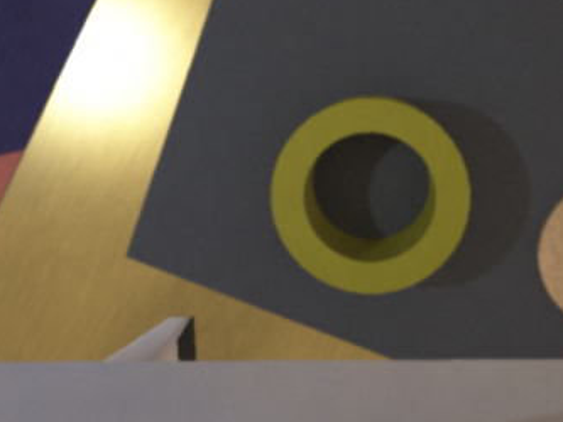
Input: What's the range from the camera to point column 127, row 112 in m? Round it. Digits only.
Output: 0.41
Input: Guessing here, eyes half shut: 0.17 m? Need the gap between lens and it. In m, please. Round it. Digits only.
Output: 0.41
